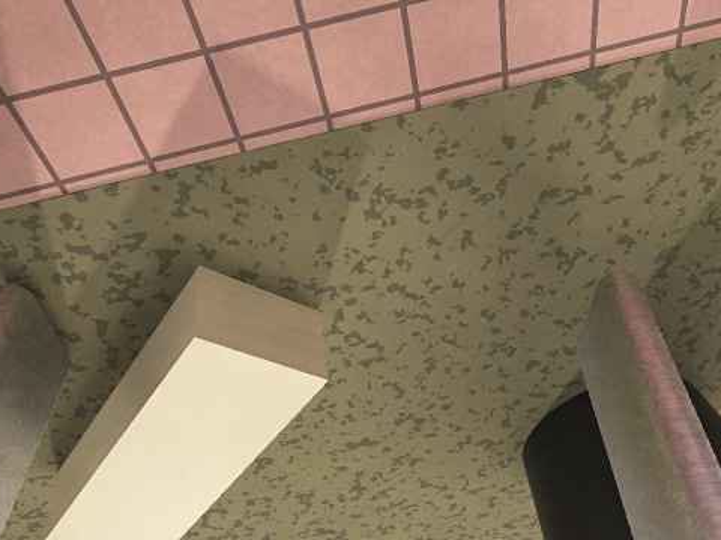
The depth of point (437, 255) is 115 mm.
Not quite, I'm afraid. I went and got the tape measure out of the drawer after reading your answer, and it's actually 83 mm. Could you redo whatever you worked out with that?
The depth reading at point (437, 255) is 83 mm.
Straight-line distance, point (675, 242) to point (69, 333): 84 mm.
